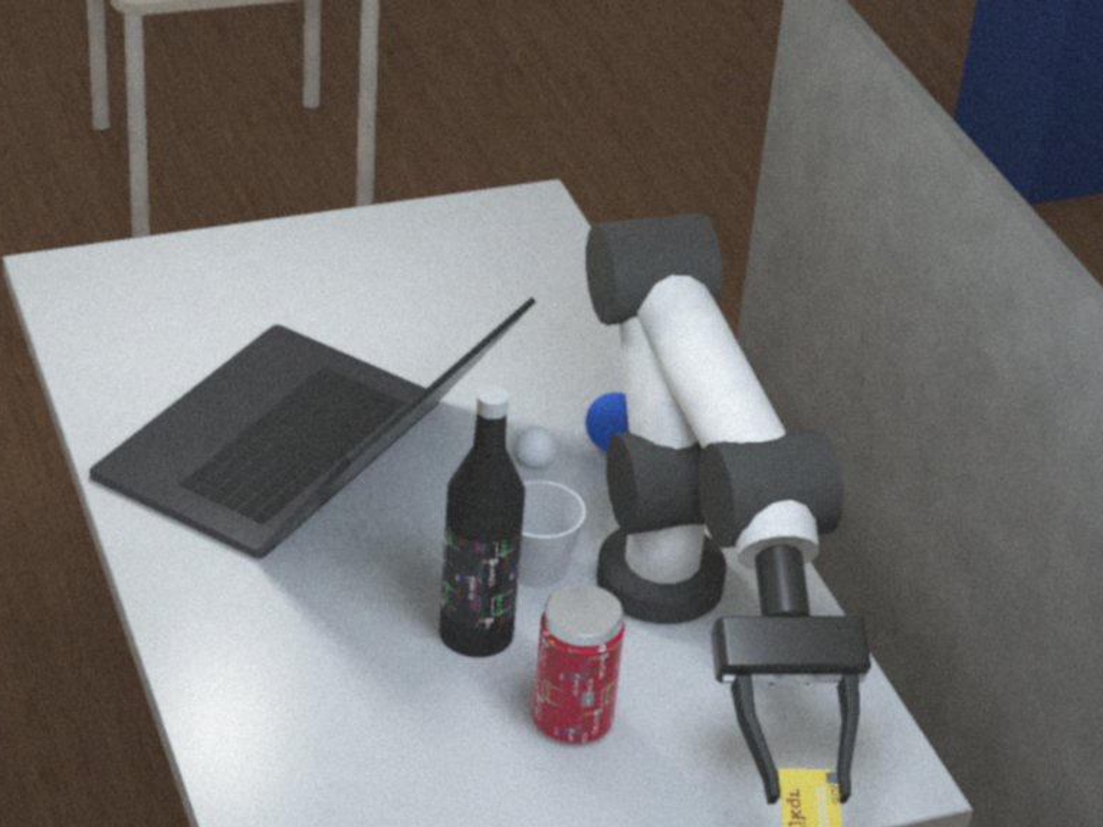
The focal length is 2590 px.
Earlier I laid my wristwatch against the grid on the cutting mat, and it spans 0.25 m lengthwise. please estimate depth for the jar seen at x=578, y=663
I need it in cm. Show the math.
Real size ≈ 15.6 cm
Edges: (571, 743), (585, 585)
Apparent size = sqrt((585 - 571)^2 + (743 - 585)^2) = 159 px
Distance from the camera = focal length * real size / apparent size = 2590 * 15.6 / 159 = 254.1 cm
